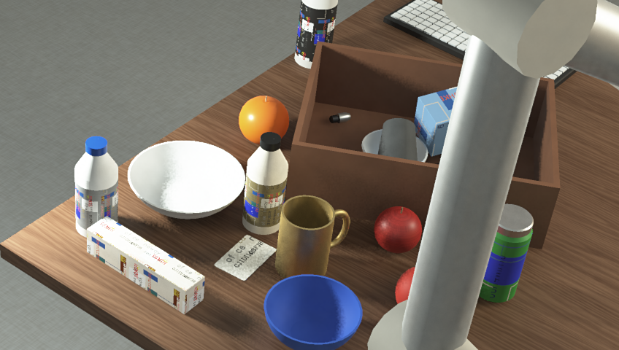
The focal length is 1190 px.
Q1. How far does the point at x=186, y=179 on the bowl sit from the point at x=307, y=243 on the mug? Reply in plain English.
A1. Close to 29 cm.

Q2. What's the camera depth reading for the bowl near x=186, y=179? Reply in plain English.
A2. Approximately 186 cm.

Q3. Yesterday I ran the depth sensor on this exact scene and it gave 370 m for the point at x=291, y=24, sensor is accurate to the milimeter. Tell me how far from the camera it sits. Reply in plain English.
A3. Roughly 368 cm. The 370 m figure must have the wrong number or unit.

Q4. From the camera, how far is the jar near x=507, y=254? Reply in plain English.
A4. That's 165 cm.

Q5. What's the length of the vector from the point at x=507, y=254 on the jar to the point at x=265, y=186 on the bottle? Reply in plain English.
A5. Around 36 cm, point to point.

